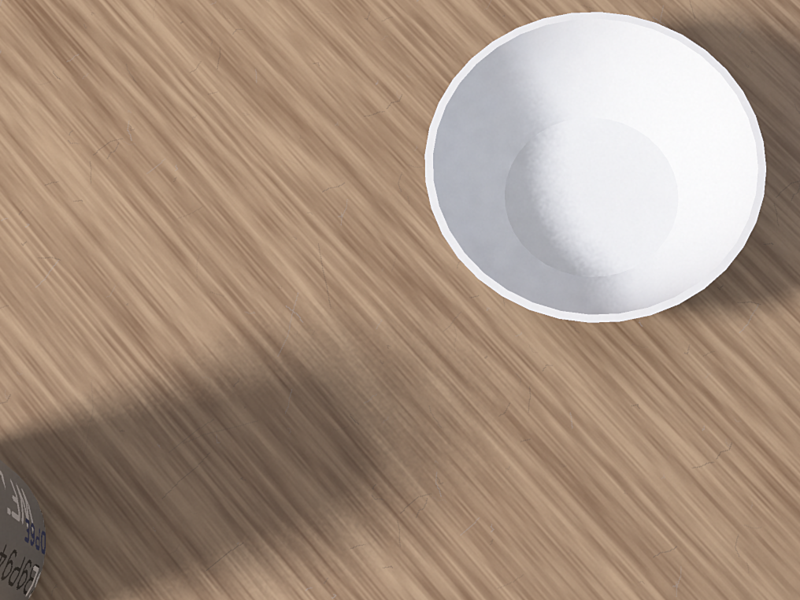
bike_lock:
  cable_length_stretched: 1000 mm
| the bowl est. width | 126 mm |
